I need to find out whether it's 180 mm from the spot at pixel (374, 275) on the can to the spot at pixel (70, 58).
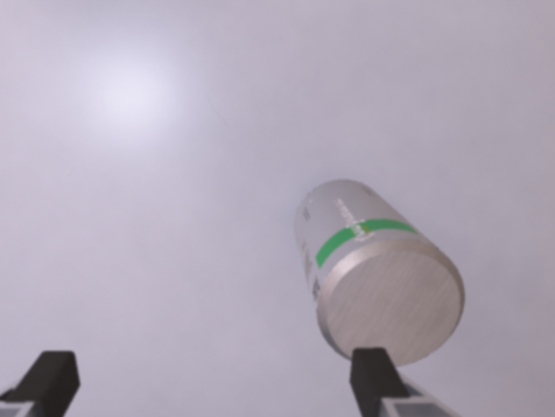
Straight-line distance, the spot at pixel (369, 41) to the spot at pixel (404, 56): 24 mm.
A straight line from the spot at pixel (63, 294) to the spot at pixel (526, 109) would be 355 mm long.
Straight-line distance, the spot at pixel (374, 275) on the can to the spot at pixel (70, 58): 228 mm.
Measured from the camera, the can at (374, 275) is 174 mm away.
